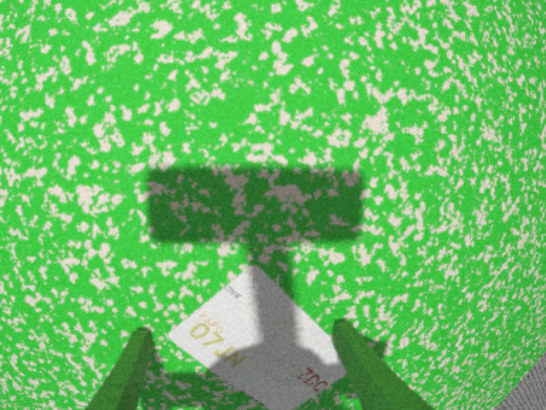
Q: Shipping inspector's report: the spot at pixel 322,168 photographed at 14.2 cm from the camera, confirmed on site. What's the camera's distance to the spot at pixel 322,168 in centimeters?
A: 14.2 cm.
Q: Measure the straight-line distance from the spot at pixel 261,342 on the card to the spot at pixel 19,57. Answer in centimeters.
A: 19.6 cm.
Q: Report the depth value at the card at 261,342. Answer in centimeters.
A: 15.7 cm.
